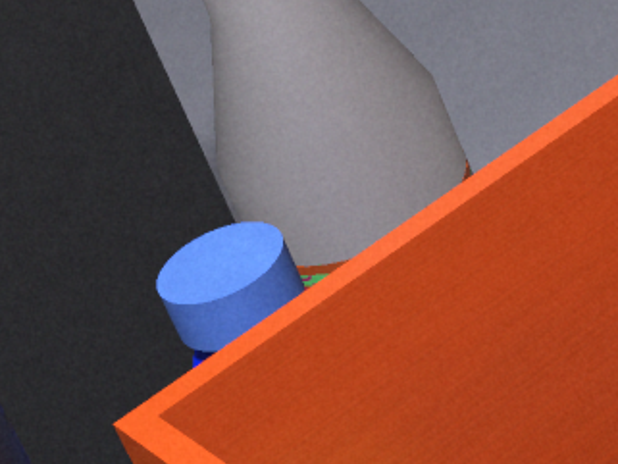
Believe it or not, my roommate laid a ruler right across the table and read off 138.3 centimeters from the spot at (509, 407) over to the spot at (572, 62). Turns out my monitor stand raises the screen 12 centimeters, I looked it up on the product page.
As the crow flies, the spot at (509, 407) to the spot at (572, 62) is 138.3 centimeters.
